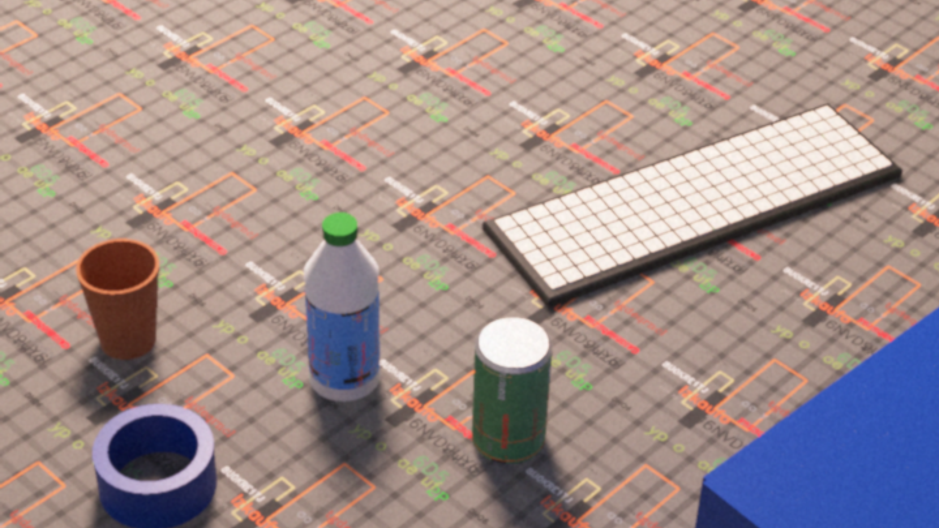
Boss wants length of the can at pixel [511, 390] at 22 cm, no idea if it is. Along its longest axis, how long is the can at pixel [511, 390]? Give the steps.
Distance ~ 157.5 cm
Edges: (506, 463), (515, 318)
Size in pixels = sqrt((515 - 506)**2 + (463 - 318)**2) = 145 px
Focal length ~ 1820 px
Actual size = distance * size in pixels / focal length = 157.5 * 145 / 1820 = 12.5 cm
